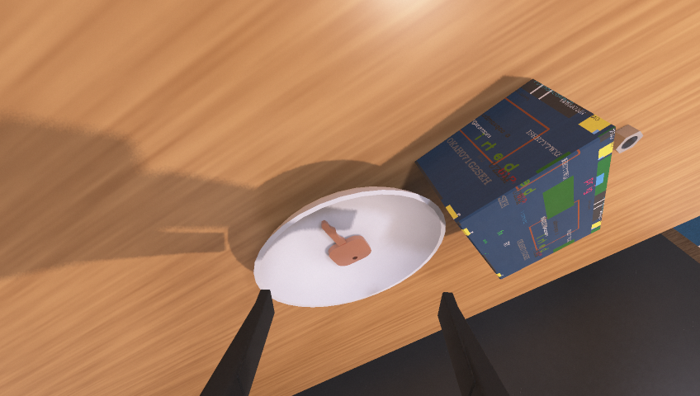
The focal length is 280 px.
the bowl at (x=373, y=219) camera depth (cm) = 18
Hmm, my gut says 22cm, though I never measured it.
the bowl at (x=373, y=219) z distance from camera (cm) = 18
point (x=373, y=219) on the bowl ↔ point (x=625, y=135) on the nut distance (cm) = 18
